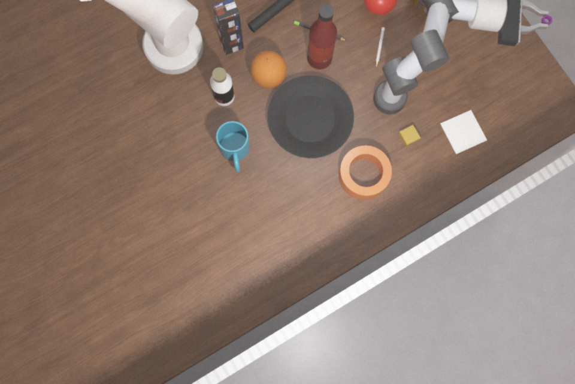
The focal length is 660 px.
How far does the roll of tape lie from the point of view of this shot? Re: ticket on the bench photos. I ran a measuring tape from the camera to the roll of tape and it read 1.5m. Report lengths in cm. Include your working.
Depth ≈ 150.0 cm (given)
So the depth is 150.0 cm.
